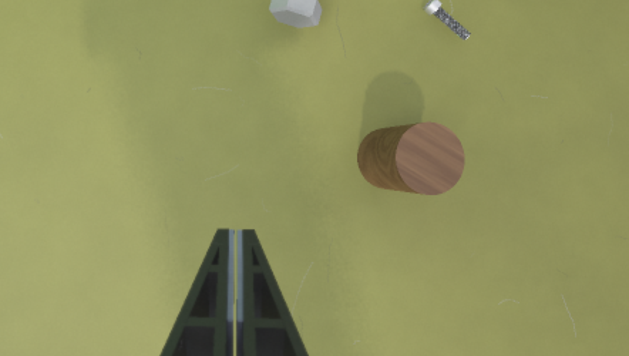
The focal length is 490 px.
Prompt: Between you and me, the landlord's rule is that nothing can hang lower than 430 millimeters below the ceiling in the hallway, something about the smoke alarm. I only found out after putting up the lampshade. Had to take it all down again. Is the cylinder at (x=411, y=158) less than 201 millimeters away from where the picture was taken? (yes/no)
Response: no

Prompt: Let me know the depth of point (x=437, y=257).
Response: 306 millimeters

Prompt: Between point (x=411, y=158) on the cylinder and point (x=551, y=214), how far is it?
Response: 125 millimeters

